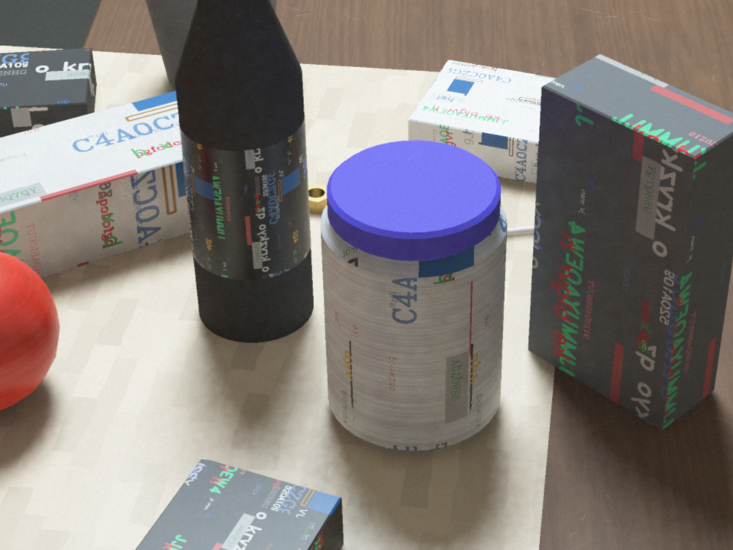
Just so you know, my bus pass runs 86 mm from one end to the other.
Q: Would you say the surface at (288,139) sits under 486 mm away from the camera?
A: nope
